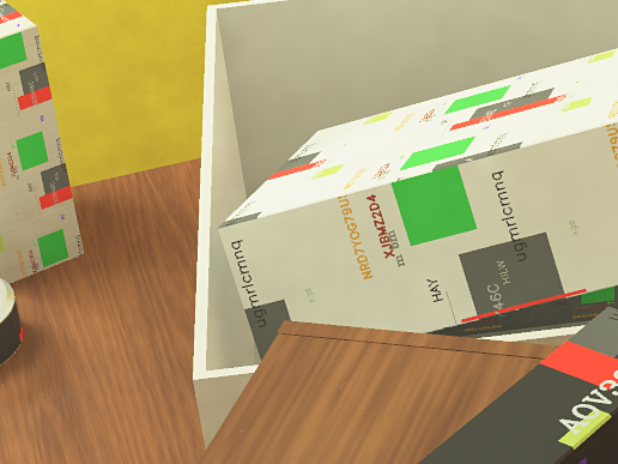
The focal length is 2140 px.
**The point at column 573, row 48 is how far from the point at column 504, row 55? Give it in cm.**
~4.3 cm

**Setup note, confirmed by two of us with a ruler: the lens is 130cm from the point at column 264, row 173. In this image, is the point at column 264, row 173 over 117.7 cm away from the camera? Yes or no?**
Yes.

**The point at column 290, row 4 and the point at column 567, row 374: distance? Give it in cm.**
It comes to 60.3 cm.

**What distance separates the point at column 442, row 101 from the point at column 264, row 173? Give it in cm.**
18.1 cm

